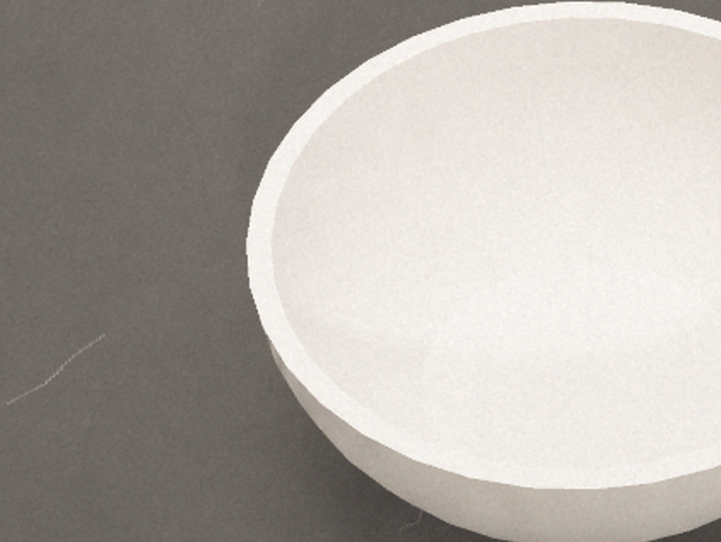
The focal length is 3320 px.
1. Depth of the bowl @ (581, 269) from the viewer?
17.4 inches
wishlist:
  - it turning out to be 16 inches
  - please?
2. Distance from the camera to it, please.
17.4 inches
